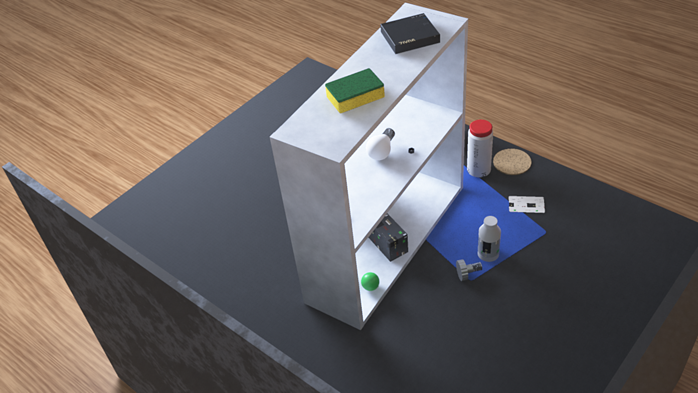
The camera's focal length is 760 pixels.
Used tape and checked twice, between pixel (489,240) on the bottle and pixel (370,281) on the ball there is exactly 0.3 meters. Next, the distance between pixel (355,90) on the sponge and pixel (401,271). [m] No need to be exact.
0.6 meters
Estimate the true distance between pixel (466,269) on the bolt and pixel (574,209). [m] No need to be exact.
0.4 meters
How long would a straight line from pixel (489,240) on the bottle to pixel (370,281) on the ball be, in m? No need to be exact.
0.3 meters
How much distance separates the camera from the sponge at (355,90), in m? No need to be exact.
1.5 meters
